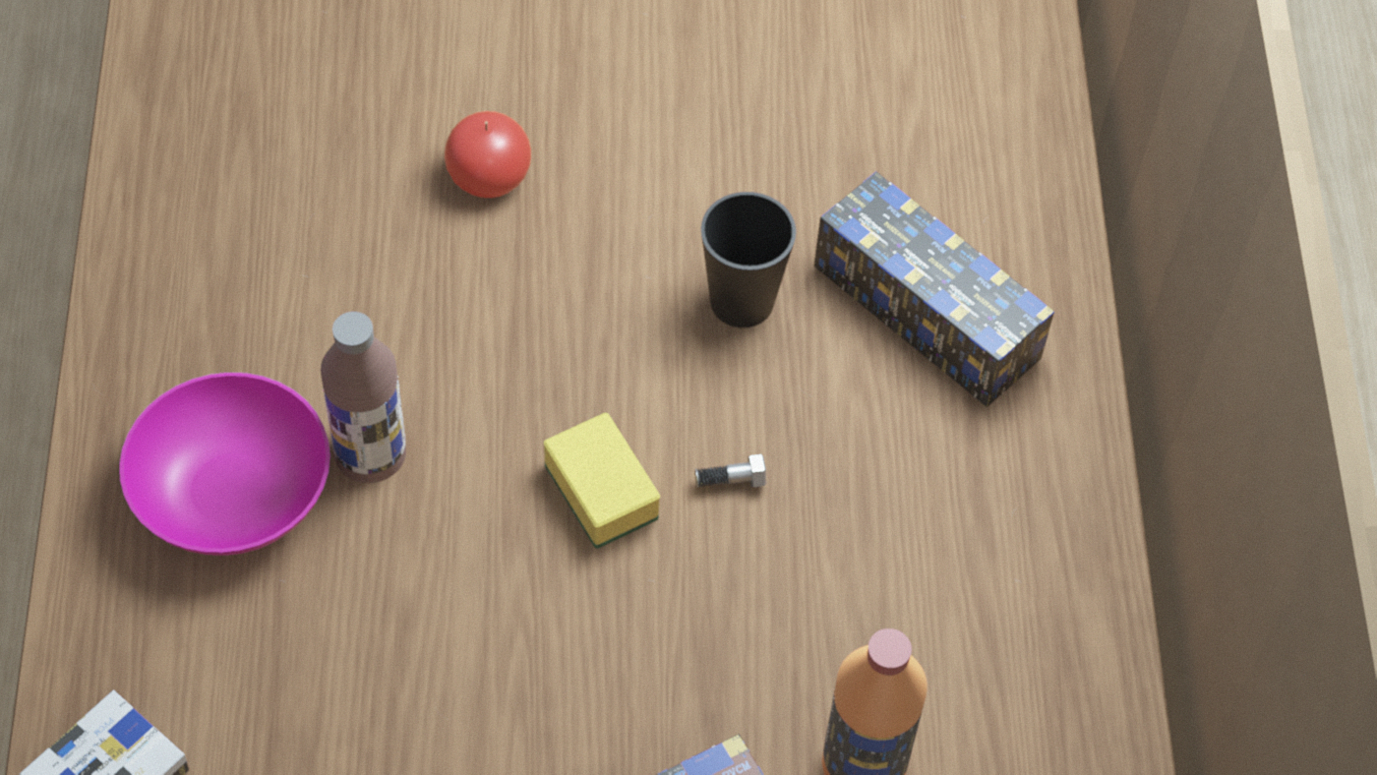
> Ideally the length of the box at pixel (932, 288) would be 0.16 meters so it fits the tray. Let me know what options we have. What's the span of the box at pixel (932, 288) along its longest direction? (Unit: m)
Somewhere around 0.21 meters.
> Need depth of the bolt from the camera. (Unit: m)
Around 2.06 meters.
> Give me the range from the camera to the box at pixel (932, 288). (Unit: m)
It's about 2.09 meters away.
